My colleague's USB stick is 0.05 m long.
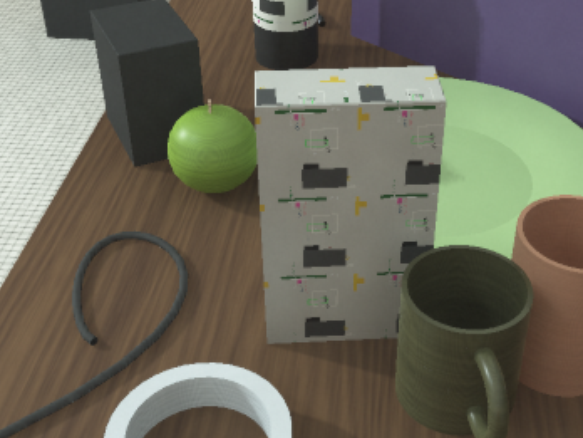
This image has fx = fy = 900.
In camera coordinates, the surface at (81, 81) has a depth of 2.283 m.
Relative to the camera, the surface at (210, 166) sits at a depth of 0.646 m.
